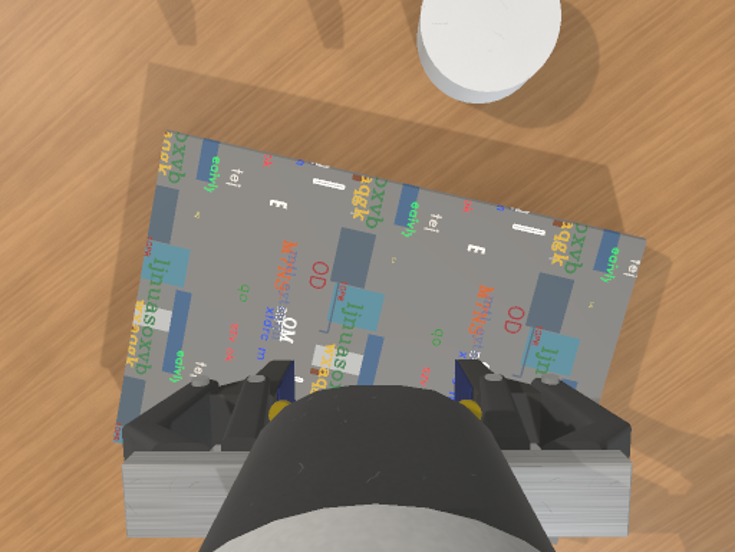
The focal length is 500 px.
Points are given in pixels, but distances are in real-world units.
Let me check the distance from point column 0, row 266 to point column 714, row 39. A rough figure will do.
about 34 cm
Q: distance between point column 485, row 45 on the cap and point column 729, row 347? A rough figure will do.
about 18 cm
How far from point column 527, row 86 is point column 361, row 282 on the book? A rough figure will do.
about 11 cm
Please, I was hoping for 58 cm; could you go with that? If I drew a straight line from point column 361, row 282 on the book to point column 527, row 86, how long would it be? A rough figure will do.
about 11 cm
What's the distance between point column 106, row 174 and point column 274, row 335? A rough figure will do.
about 11 cm
